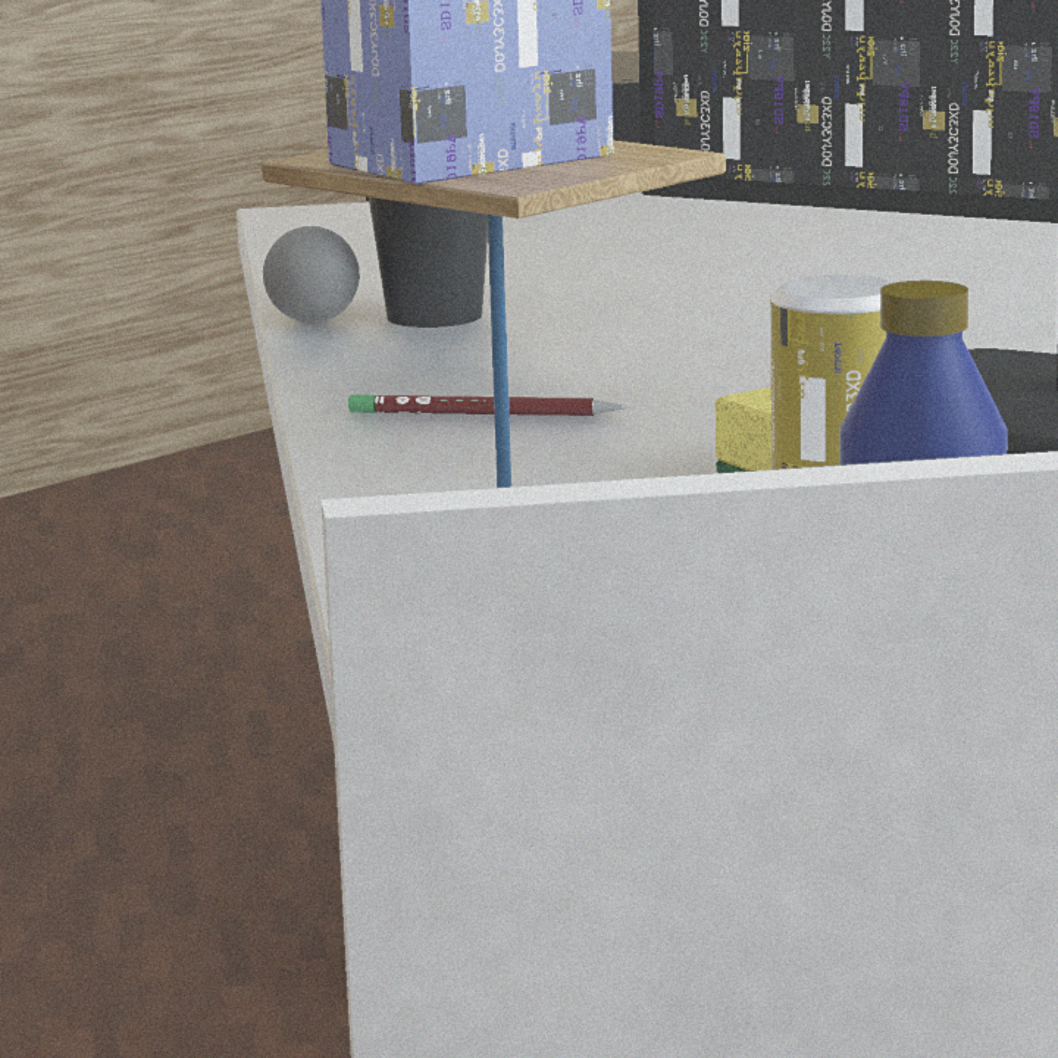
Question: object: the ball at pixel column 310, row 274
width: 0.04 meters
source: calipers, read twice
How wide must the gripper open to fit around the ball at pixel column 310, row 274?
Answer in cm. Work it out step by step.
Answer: Actual size = 4.0 cm (your figure)
No estimate is needed, so the answer is 4.0 cm.
